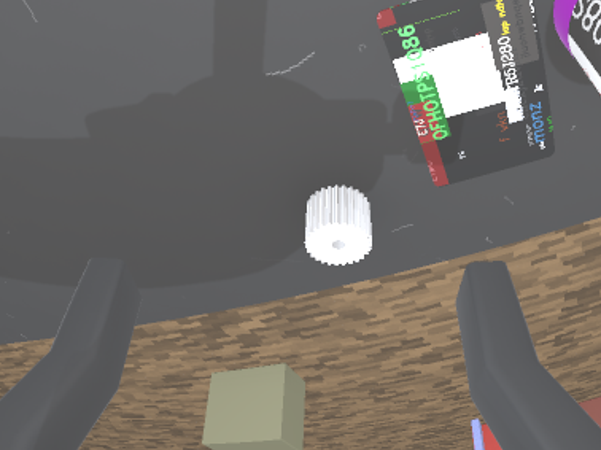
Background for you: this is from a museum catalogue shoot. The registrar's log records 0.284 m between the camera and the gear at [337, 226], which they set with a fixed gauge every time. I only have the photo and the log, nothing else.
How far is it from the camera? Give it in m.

0.284 m

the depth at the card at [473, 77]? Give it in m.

0.24 m

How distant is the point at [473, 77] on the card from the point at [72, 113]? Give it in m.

0.216 m

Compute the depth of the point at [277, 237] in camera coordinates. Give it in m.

0.338 m

